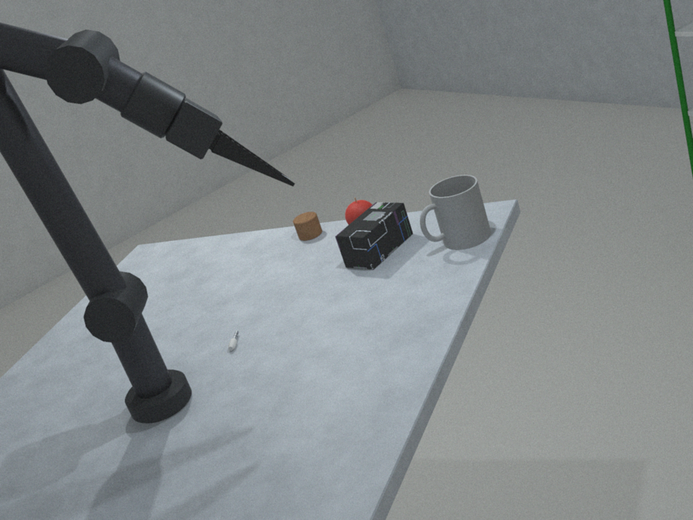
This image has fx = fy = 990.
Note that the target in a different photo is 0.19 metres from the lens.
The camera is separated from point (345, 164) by 4.89 metres.
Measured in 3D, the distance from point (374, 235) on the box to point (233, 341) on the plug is 0.32 metres.
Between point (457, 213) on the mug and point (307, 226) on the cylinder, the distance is 0.37 metres.
